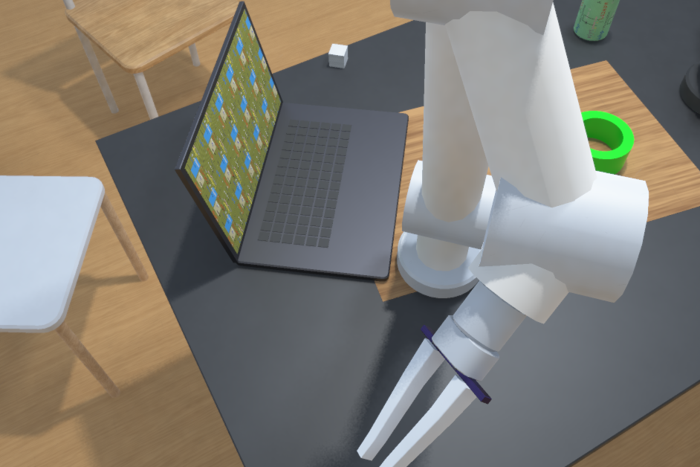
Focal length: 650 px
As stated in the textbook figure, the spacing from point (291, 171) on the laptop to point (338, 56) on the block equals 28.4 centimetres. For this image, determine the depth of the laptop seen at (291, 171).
~109.7 centimetres.
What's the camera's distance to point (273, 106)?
~114.4 centimetres.
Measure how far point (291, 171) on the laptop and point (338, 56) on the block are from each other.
28.4 centimetres.
